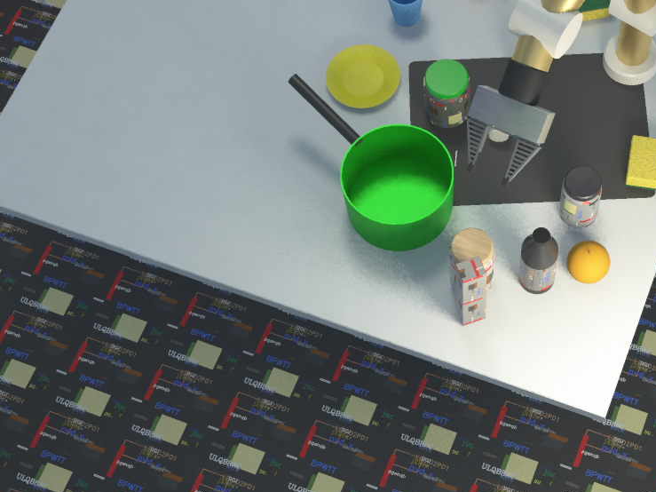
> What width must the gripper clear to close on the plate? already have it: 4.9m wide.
4.9m can't be right. It looks like about 0.14m.
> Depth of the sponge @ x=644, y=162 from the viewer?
approx. 2.54m
